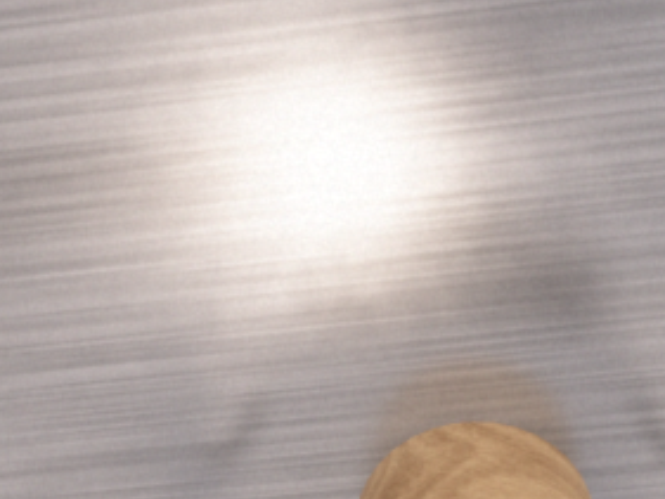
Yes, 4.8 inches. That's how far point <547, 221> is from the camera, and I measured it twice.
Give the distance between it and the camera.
4.8 inches
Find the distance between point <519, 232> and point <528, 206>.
0.2 inches
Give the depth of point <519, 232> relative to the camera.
4.9 inches
